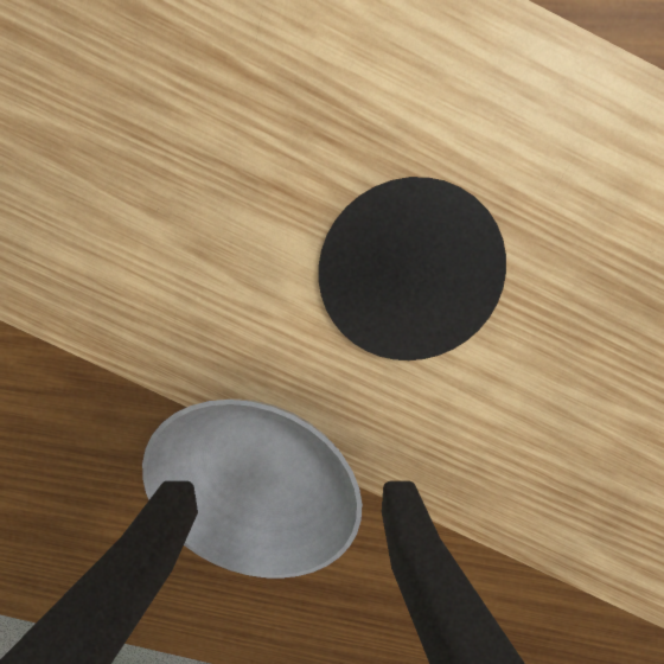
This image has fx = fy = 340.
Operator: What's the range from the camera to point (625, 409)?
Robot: Approximately 192 mm.
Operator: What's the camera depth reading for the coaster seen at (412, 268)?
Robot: 177 mm, roughly.
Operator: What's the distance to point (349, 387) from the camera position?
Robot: Its depth is about 210 mm.
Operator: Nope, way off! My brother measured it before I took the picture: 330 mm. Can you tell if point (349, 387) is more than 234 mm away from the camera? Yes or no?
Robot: Yes
